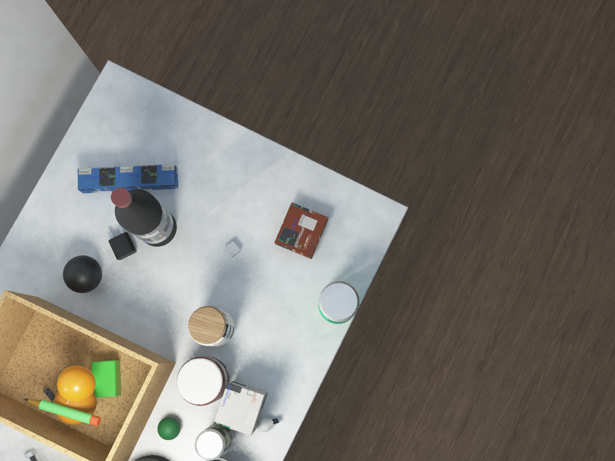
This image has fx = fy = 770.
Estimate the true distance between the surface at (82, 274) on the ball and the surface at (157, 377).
25 cm

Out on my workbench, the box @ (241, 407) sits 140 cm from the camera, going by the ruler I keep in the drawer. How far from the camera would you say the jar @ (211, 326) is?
140 cm

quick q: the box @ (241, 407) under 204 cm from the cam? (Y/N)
Y

